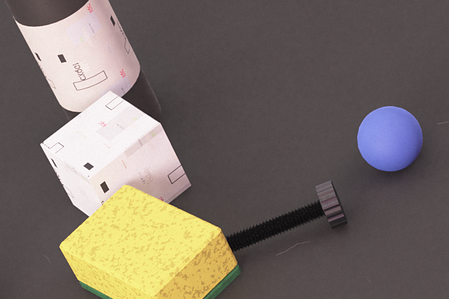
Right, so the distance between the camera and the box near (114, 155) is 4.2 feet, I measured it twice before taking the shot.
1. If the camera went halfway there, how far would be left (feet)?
2.1 feet
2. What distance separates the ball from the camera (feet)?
4 feet
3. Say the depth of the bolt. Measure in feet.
4.1 feet
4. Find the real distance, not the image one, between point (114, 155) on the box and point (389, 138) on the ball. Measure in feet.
0.6 feet
